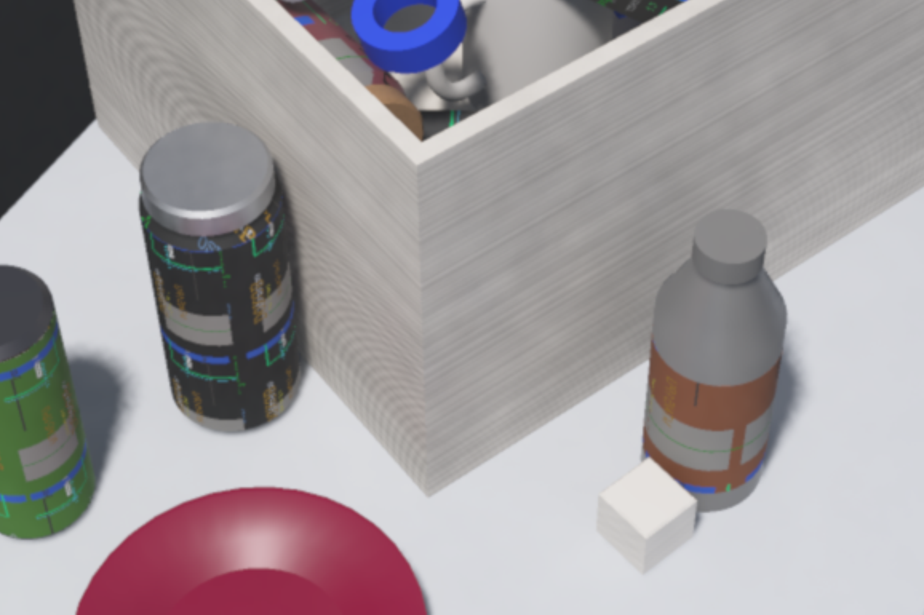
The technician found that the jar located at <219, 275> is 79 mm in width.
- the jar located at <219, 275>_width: 79 mm.
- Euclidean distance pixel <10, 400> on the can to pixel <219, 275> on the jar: 133 mm.
